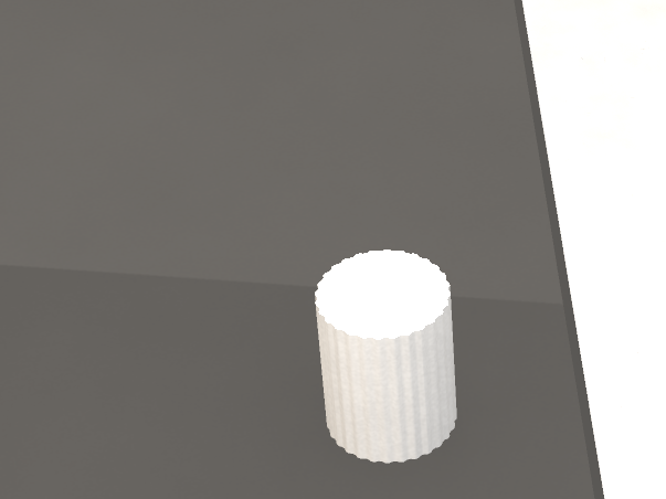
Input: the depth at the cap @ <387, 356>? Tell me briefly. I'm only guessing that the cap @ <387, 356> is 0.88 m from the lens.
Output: 0.484 m or so.
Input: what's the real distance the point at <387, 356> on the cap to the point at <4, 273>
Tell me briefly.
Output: I get 0.1 m.
